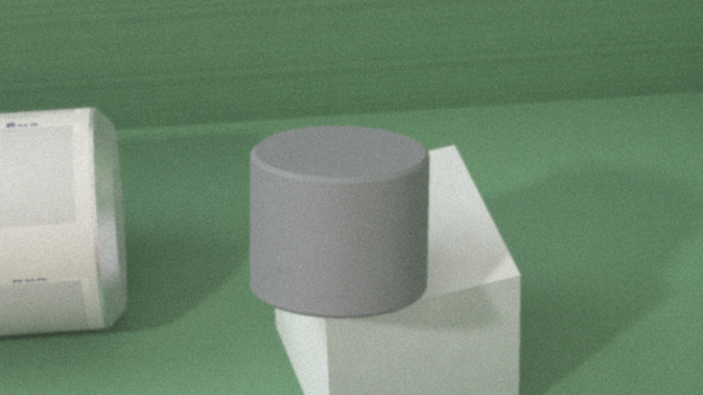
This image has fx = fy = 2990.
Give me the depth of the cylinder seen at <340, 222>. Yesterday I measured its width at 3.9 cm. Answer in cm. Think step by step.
True size ≈ 3.9 cm (as stated)
Opposite edges: (251, 221), (428, 222)
Apparent size = √((428 − 251)² + (222 − 221)²) = 177 px
Depth = focal length × true size ÷ apparent size = 2990 × 3.9 ÷ 177 = 65.9 cm
